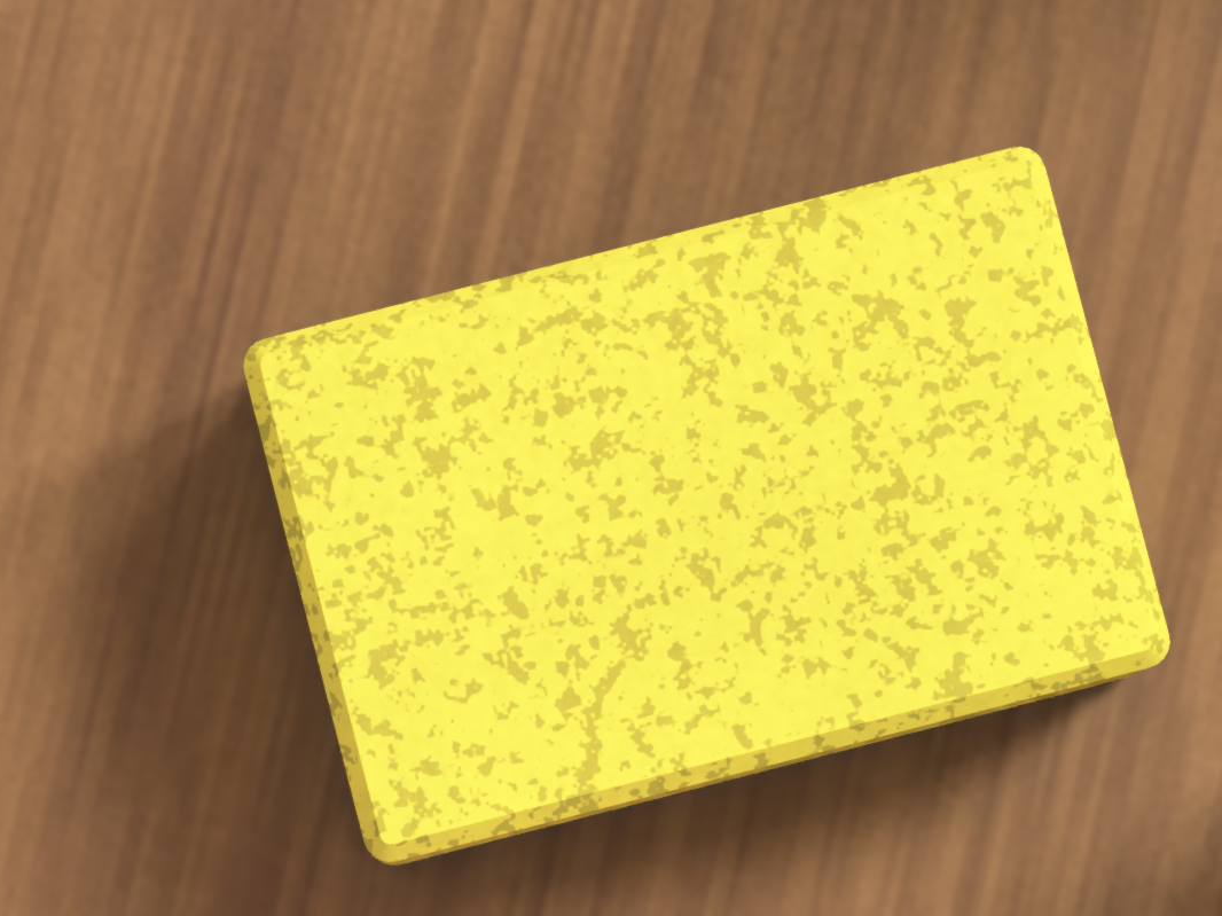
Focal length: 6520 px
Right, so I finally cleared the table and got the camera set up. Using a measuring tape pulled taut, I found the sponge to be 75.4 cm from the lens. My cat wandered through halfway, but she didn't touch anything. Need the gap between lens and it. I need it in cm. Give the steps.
Distance from the camera = 75.4 cm, as given
So the depth is 75.4 cm.
